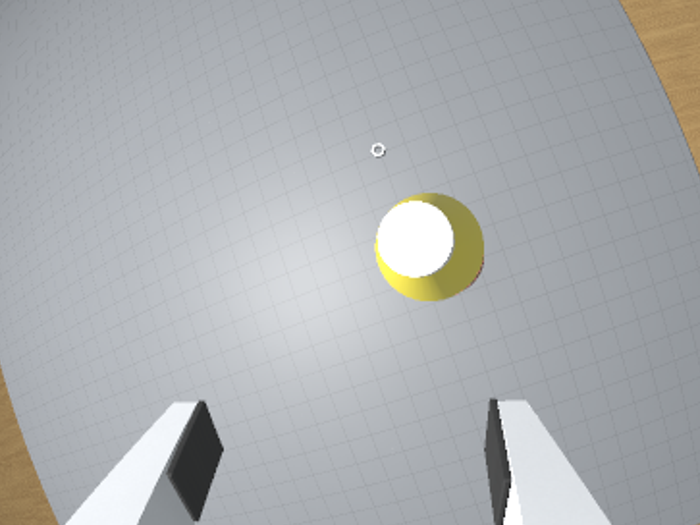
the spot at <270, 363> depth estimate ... 38.4 cm
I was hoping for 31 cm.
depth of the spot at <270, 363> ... 38.4 cm
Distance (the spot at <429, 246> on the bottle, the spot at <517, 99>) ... 20.9 cm
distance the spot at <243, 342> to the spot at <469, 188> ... 21.4 cm
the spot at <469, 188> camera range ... 34.5 cm
